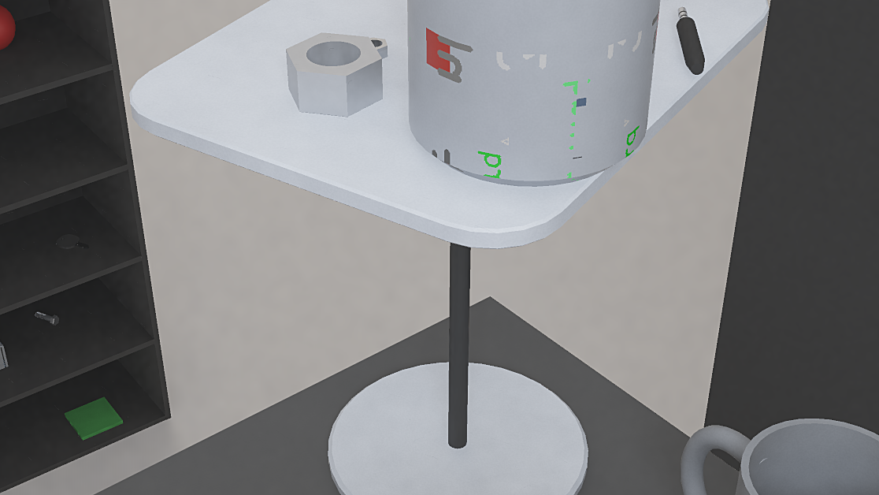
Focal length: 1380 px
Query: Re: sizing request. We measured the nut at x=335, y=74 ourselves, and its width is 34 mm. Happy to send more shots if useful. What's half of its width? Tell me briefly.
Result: That would be 17 mm.
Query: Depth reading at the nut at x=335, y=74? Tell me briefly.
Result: It's 491 mm away.
